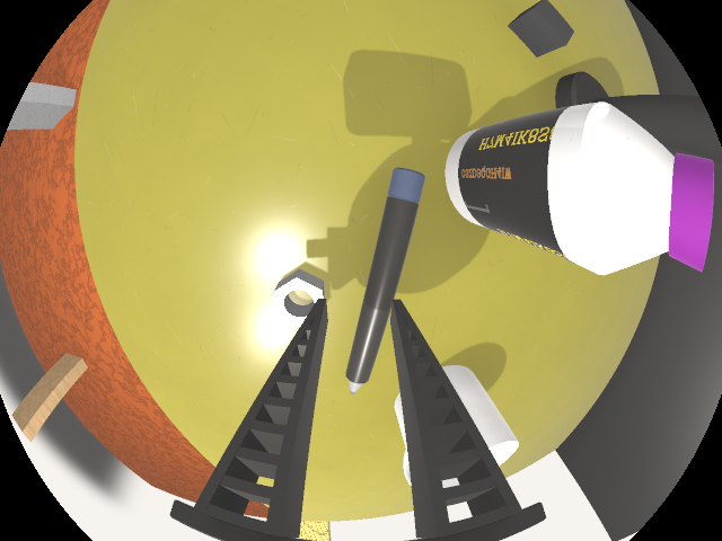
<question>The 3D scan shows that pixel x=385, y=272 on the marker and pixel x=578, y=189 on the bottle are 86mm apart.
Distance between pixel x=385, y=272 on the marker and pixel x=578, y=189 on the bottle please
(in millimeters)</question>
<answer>The answer is 86mm.</answer>
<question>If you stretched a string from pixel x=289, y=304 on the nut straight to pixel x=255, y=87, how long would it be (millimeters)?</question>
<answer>It comes to 116mm.</answer>
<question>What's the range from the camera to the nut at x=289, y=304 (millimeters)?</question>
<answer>The camera is 121mm from the nut at x=289, y=304.</answer>
